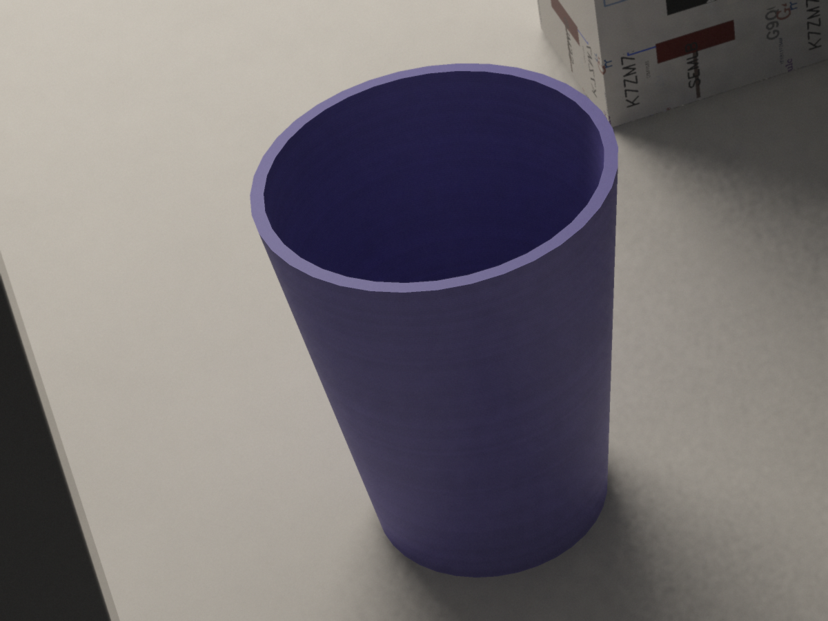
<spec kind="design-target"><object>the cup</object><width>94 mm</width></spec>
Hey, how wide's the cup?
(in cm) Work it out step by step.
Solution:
Distance ~ 51.6 cm
Opposite edges: (293, 314), (612, 324)
Size in the image = sqrt((612 - 293)**2 + (324 - 314)**2) = 319 px
Focal length ~ 2370 px
True size = distance * size in the image / focal length = 51.6 * 319 / 2370 = 6.9 cm
